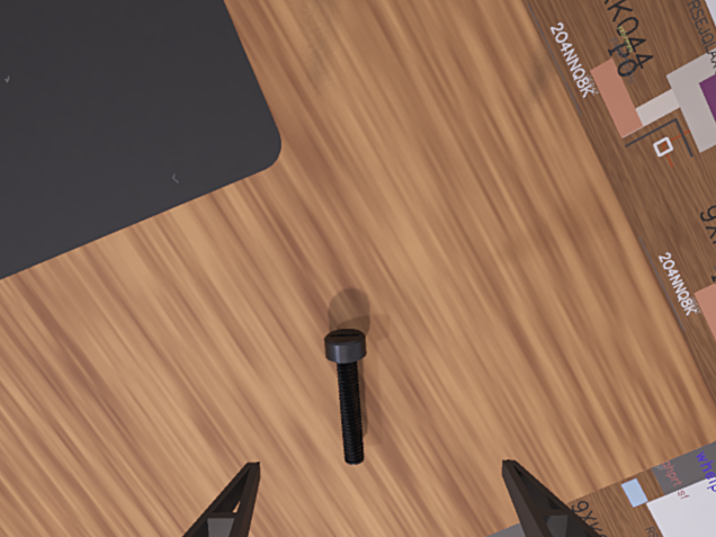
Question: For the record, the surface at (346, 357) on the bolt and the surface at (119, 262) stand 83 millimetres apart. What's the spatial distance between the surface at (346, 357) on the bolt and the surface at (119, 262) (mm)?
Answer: 83 millimetres.

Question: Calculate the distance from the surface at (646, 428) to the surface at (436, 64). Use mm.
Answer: 139 millimetres.

